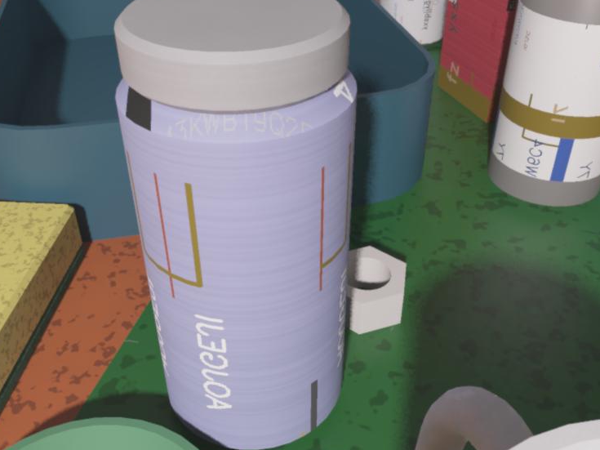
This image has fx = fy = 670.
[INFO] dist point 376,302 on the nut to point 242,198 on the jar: 4.6 in.
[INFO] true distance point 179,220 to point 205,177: 0.7 in.
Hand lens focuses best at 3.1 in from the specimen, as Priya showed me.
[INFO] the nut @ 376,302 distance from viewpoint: 10.4 in.
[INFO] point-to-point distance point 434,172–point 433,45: 7.5 in.
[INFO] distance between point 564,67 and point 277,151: 7.9 in.
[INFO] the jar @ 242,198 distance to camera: 6.4 in.
